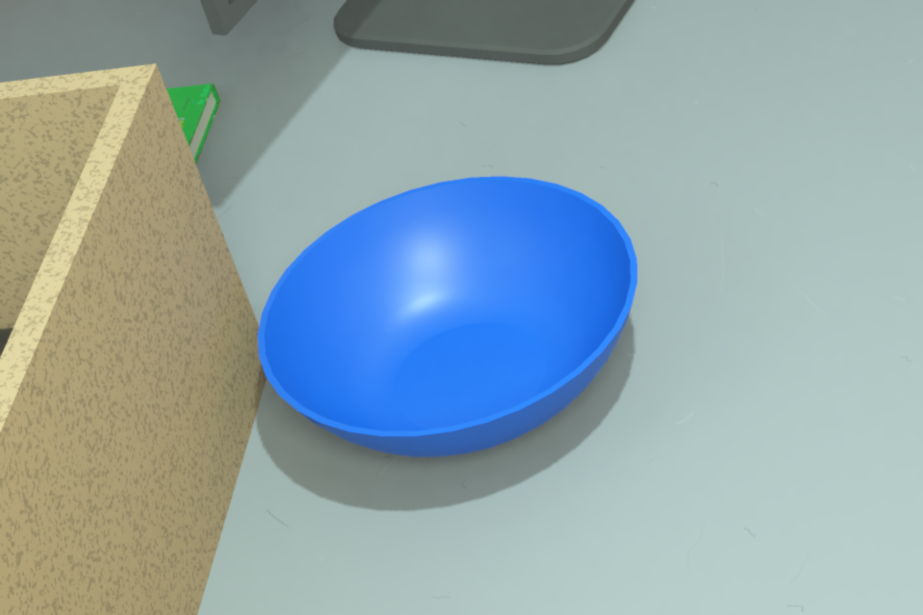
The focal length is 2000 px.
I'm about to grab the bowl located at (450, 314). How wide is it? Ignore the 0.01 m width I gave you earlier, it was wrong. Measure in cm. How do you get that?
Distance from the camera ~ 85.2 cm
Edge pixels: (268, 379), (635, 257)
Apparent size = sqrt((635 - 268)**2 + (379 - 257)**2) = 387 px
True size = distance from the camera * apparent size / focal length = 85.2 * 387 / 2000 = 16.5 cm
